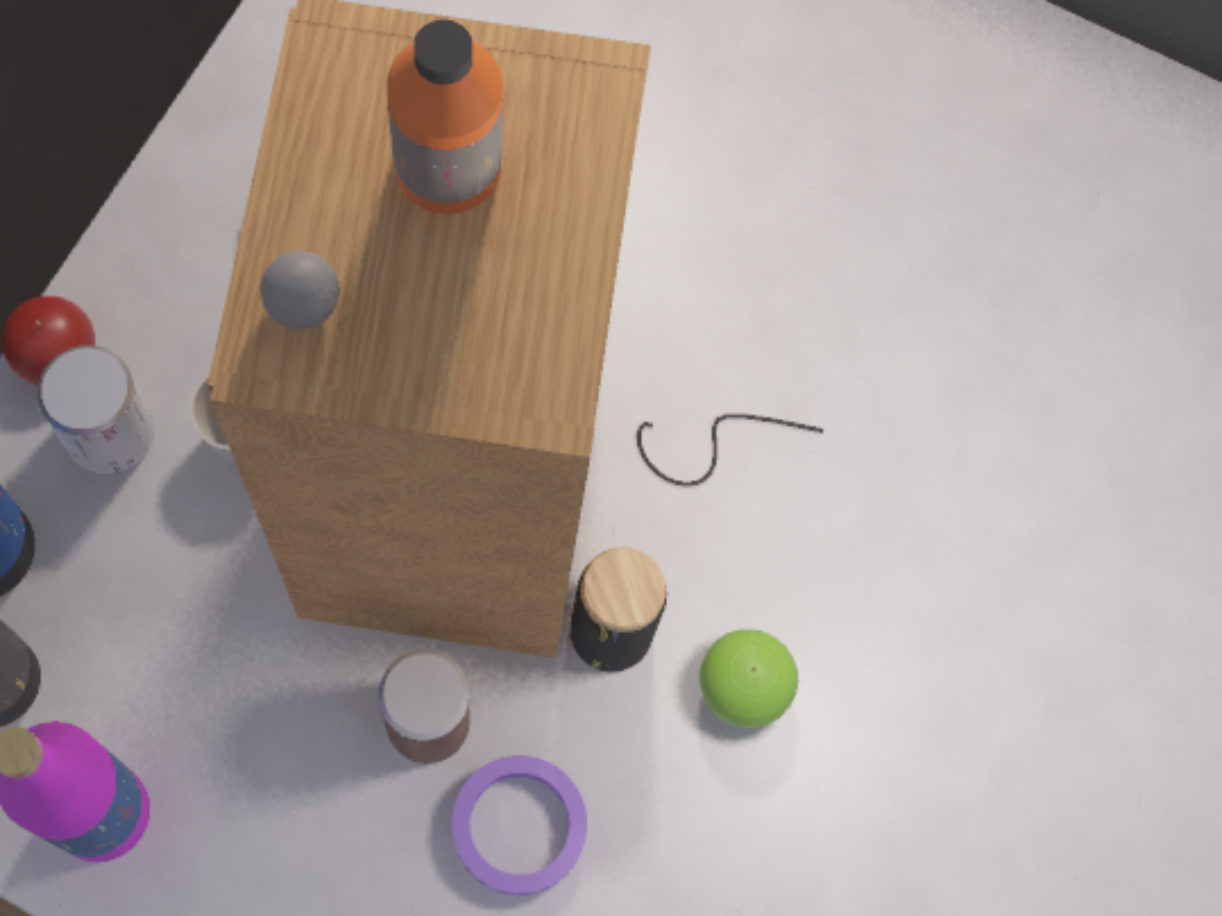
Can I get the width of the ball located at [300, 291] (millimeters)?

41

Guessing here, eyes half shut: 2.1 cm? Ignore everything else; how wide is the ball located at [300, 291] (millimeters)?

41

